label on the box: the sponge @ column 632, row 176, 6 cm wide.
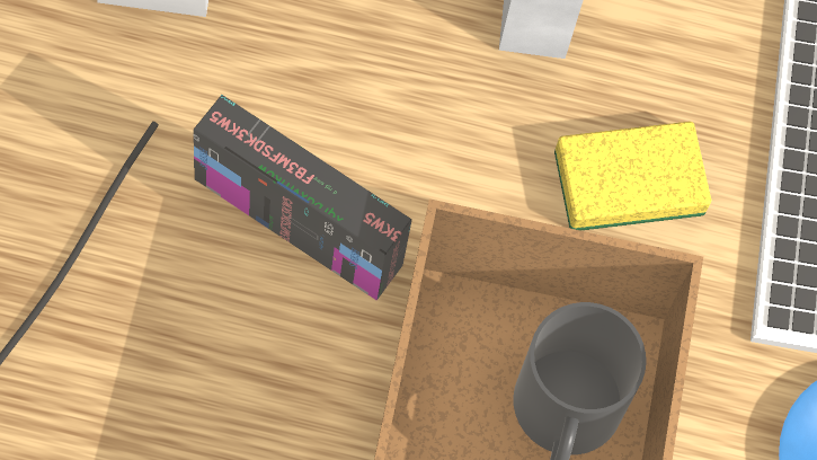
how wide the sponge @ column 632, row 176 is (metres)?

0.06 m

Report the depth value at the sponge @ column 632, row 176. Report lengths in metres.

1.42 m

